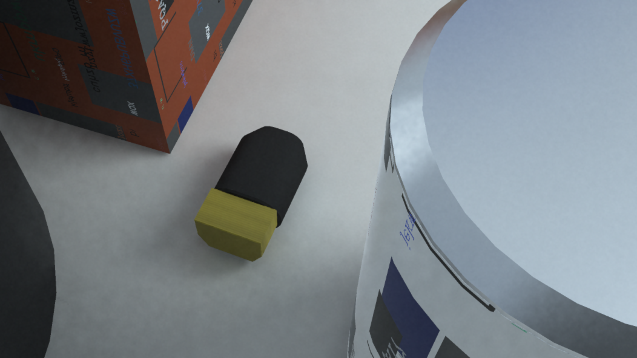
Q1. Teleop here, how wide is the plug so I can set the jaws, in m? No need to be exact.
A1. about 0.02 meters

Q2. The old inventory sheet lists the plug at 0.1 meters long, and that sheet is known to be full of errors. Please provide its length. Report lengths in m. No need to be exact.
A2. about 0.04 meters

